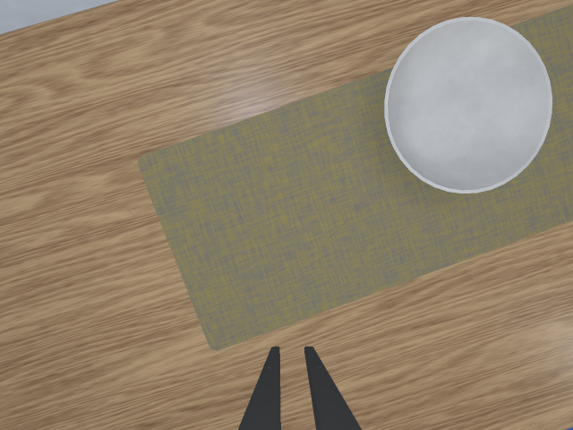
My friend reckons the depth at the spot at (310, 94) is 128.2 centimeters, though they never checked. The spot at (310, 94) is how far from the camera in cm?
30.4 cm
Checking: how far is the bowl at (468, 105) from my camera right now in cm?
30.7 cm
